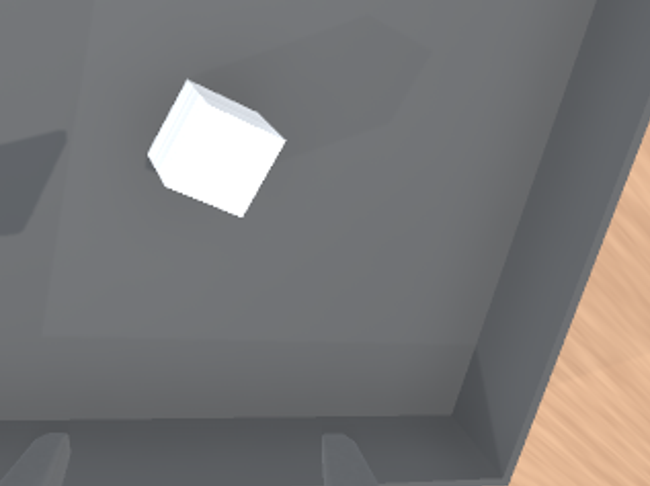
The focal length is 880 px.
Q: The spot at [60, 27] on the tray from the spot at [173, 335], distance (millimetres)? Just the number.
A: 136
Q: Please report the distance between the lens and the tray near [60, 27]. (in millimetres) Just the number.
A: 288
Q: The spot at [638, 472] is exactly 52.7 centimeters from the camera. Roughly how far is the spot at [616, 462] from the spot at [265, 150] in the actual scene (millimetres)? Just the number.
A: 315
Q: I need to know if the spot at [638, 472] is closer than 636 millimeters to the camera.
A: yes
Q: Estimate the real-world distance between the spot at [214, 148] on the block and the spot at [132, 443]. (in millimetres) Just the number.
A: 136
